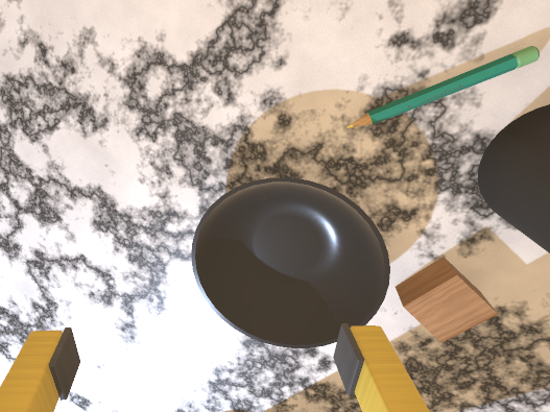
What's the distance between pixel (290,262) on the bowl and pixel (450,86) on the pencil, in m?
0.157 meters.

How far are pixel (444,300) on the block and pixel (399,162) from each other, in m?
0.097 meters.

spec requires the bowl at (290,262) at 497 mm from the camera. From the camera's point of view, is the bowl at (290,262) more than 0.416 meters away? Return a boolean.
False

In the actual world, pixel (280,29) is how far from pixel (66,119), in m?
0.185 meters.

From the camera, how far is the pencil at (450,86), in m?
0.216 meters.

